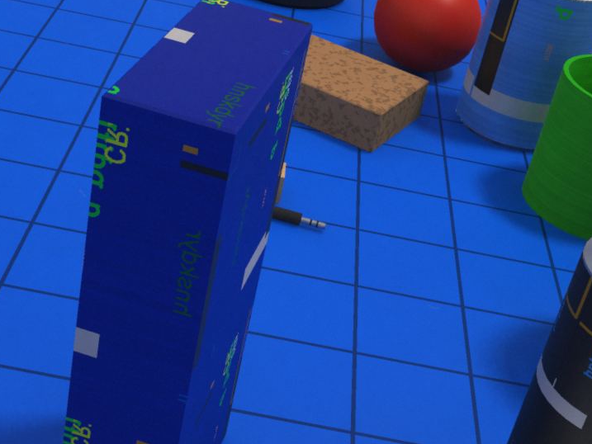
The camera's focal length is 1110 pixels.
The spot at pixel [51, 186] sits 0.577 m from the camera.
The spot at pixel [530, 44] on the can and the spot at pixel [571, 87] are 0.072 m apart.
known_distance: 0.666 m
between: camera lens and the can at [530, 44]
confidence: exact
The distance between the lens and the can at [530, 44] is 0.666 m.
